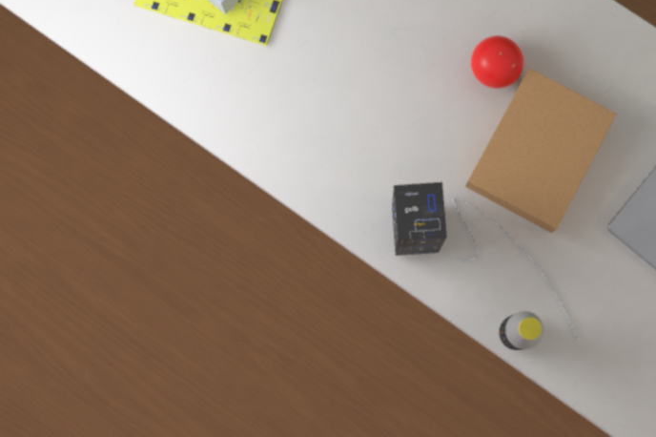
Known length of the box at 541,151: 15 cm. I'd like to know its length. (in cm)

15 cm.

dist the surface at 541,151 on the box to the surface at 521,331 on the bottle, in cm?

22 cm.

